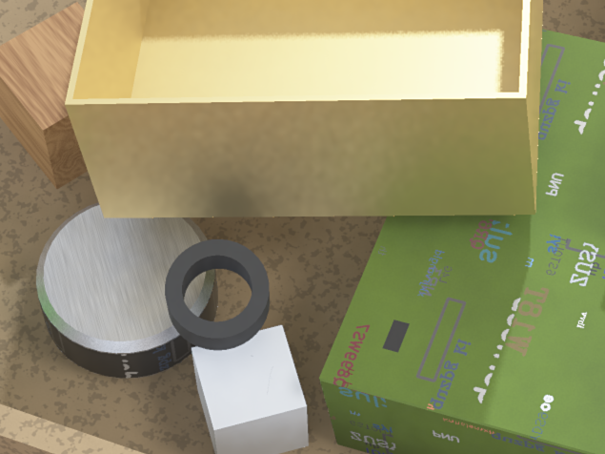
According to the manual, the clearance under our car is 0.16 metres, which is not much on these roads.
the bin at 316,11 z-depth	1.043 metres
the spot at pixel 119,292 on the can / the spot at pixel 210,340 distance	0.064 metres
